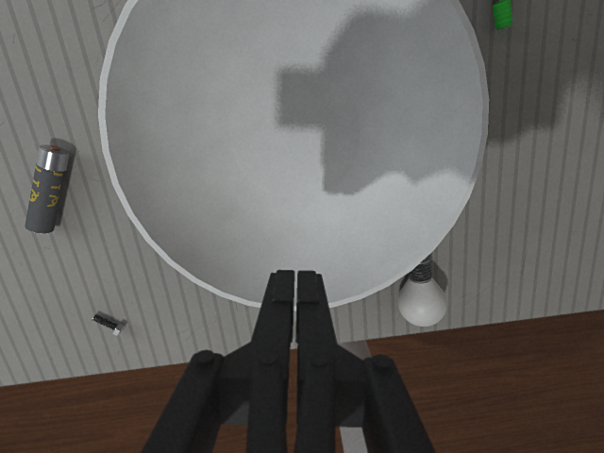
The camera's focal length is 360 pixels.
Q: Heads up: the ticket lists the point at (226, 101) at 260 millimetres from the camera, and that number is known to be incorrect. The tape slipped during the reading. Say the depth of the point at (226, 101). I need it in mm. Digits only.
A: 198
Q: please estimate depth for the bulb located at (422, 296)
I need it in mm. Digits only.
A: 219
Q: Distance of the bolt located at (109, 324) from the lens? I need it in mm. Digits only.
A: 238
